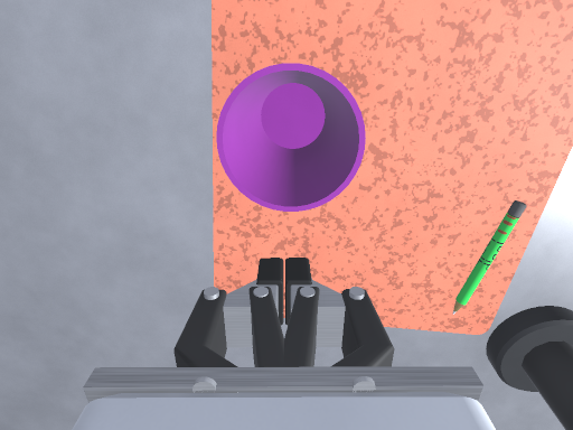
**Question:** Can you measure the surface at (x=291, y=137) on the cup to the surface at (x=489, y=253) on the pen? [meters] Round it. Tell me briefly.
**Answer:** Somewhere around 0.19 metres.

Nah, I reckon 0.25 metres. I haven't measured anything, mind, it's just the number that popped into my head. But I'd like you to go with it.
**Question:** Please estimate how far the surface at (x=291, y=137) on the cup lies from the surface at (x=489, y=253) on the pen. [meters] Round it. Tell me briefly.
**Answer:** About 0.19 metres apart.

